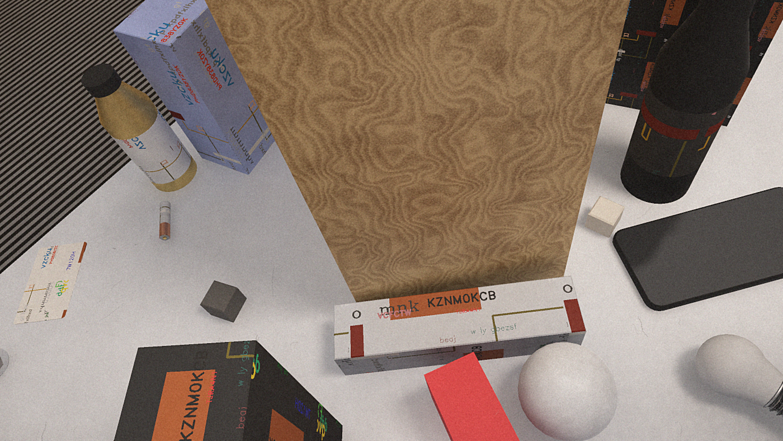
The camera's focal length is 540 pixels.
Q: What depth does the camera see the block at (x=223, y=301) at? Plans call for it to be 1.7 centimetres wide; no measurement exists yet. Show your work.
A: Real size ≈ 3.2 cm
Endpoints: (207, 292), (240, 310)
Apparent size = √((240 − 207)² + (310 − 292)²) = 38 px
Depth = focal length × real size ÷ apparent size = 540 × 3.2 ÷ 38 = 45.5 cm
